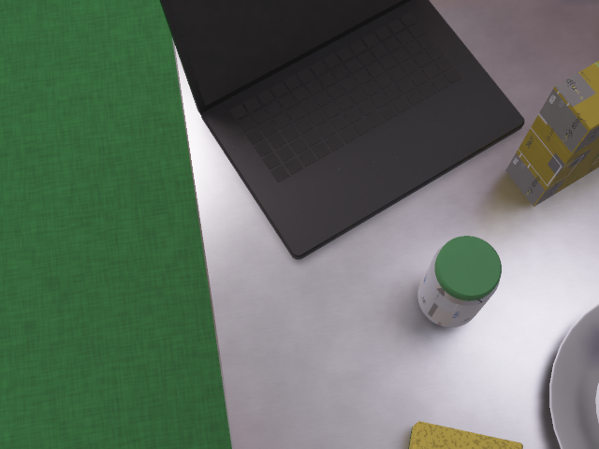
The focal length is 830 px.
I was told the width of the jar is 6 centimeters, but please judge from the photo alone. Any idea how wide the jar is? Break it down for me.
Distance ≈ 81.9 cm
Edge pixels: (432, 259), (485, 303)
Apparent size = √((485 - 432)² + (303 - 259)²) = 69 px
Physical size = distance · apparent size / focal length = 81.9 · 69 / 830 = 6.8 cm
